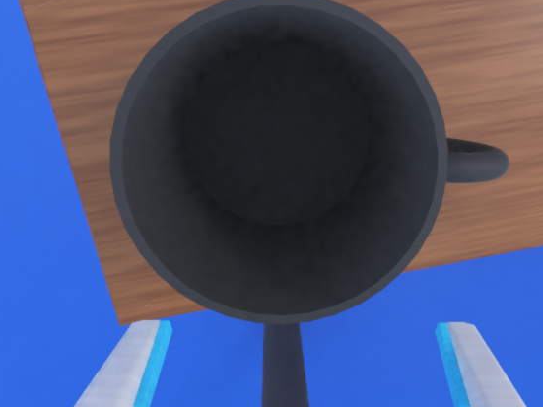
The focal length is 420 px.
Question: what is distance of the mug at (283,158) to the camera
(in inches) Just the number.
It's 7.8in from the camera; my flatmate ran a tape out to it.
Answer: 7.8

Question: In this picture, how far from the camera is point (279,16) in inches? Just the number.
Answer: 4.7

